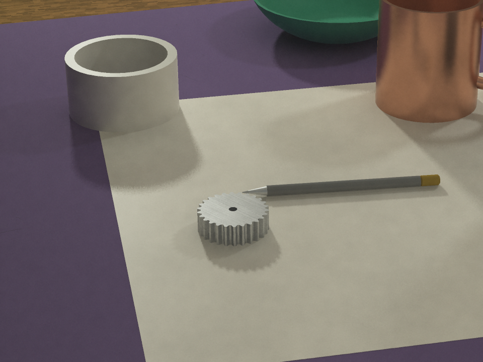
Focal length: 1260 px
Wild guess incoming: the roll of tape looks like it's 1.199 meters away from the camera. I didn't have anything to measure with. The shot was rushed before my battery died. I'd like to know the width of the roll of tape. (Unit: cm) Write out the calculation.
Distance from the camera ~ 101.9 cm
Edge pixels: (67, 85), (178, 81)
Size in pixels = sqrt((178 - 67)**2 + (85 - 81)**2) = 111 px
True size = distance from the camera * size in pixels / focal length = 101.9 * 111 / 1260 = 9.0 cm
